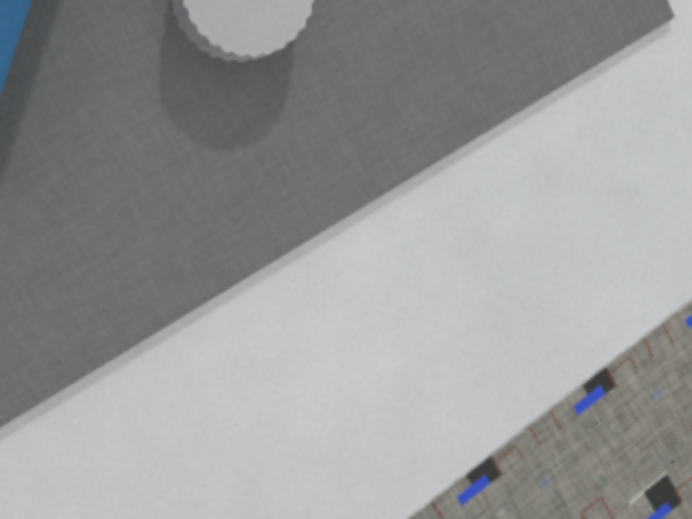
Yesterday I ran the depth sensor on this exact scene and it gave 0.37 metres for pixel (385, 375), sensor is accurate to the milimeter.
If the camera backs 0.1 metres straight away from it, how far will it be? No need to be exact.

0.47 metres

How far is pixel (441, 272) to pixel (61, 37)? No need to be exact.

About 0.15 metres

